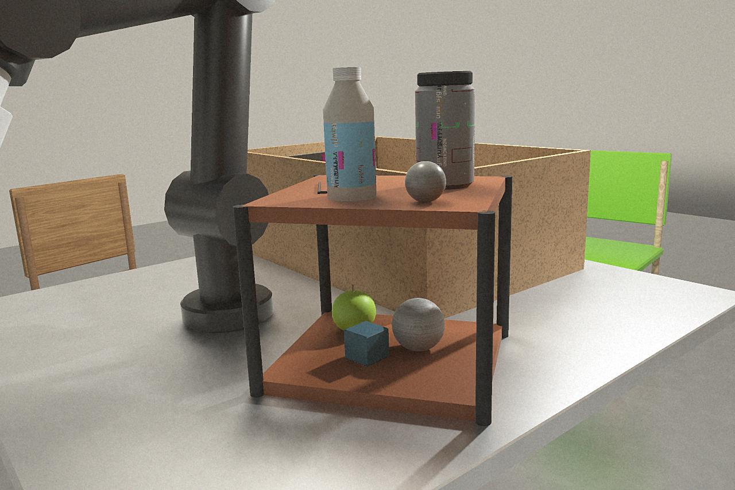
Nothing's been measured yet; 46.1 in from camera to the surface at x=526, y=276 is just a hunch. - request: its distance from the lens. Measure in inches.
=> 40.5 in.
